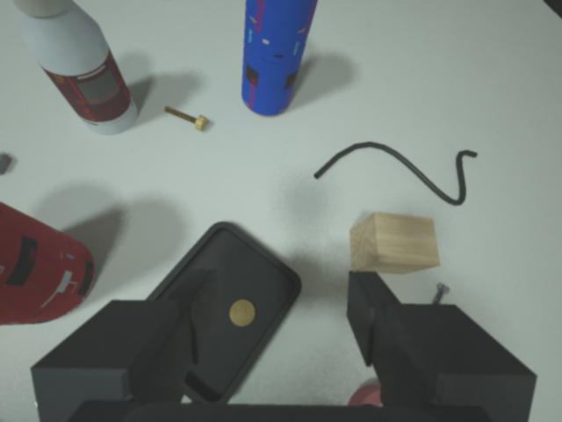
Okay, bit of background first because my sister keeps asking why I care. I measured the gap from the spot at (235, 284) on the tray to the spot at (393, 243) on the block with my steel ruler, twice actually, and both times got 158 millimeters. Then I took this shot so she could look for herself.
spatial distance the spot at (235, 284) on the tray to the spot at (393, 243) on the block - 158 millimeters
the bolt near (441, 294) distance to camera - 316 millimeters
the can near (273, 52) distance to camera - 275 millimeters
